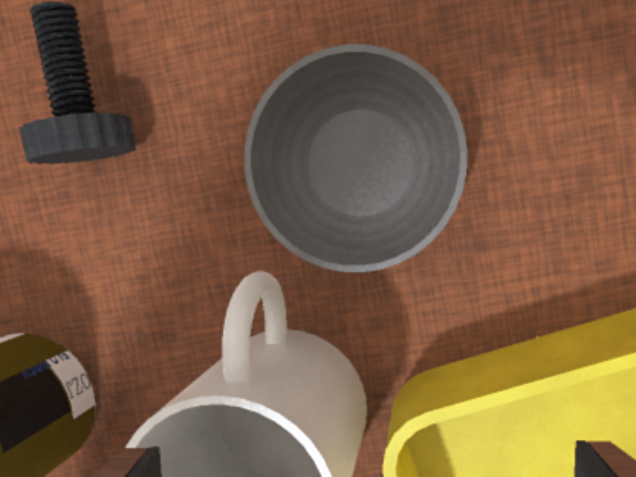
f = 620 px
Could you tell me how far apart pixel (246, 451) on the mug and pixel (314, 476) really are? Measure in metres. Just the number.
0.037
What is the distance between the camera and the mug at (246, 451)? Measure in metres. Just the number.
0.318
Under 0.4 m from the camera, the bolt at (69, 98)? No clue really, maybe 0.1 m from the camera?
yes
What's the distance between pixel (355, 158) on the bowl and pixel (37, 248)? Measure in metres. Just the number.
0.174
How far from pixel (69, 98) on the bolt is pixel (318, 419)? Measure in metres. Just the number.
0.182
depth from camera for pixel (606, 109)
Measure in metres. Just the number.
0.277
